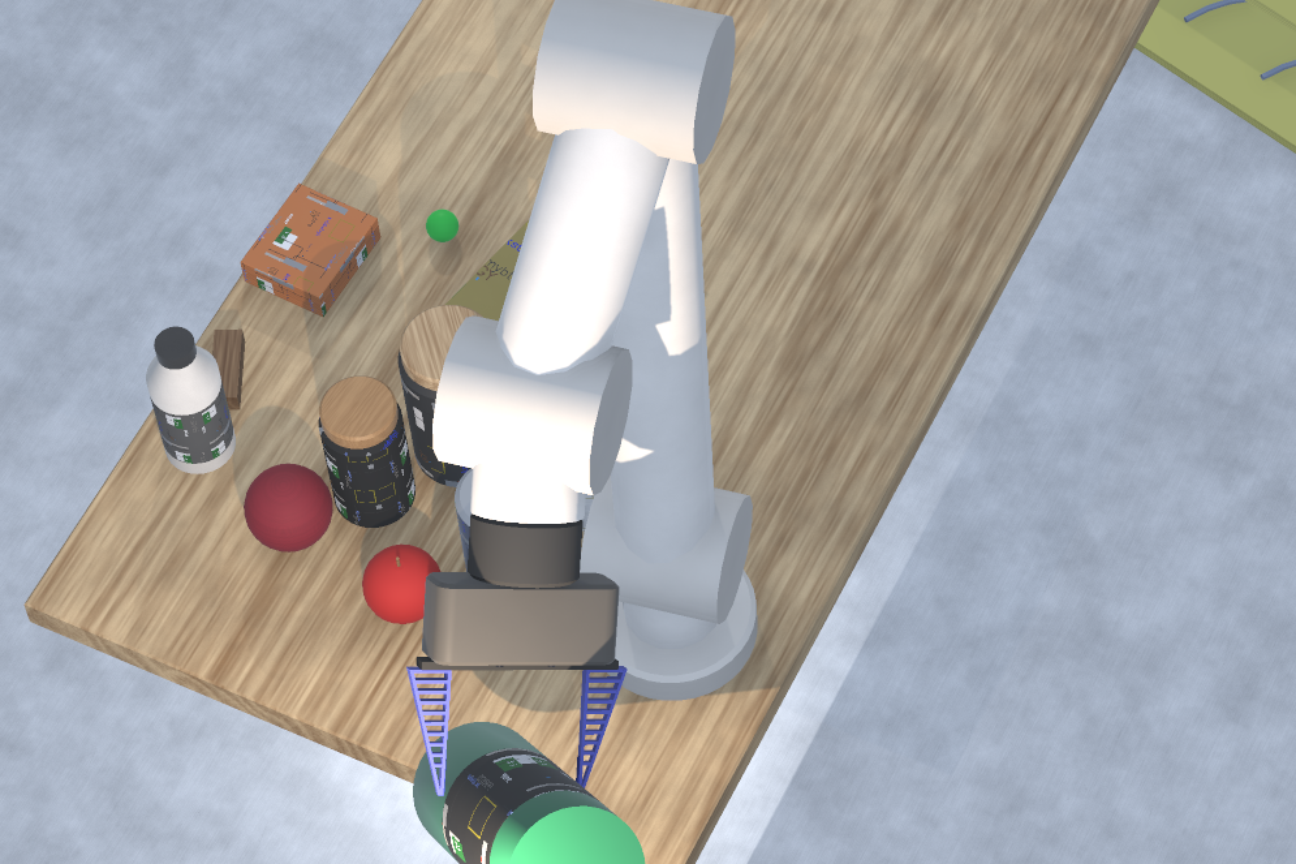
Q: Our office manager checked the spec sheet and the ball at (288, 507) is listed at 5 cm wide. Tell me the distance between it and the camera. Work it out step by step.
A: Physical span: about 5.0 cm (given)
Edge pixels: (244, 508), (332, 508)
Span in pixels = 332 - 244 = 88 px
Focal length: about 4220 px
Distance = focal length * physical span / span in pixels = 4220 * 5.0 / 88 = 239.8 cm
